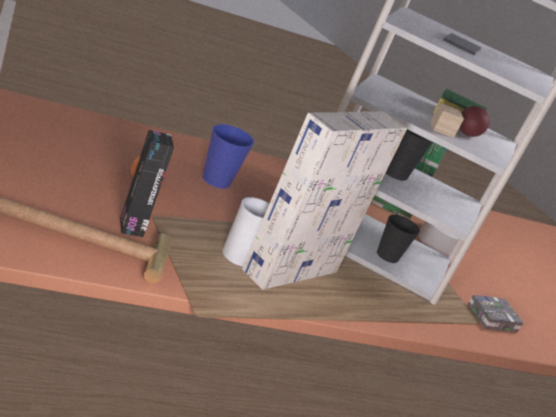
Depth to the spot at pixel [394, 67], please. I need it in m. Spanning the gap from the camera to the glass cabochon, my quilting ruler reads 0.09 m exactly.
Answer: Looks like 5.74 m.
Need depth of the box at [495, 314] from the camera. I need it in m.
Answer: About 1.56 m from the camera.
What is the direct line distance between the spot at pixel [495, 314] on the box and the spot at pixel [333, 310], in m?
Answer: Estimated: 0.35 m.
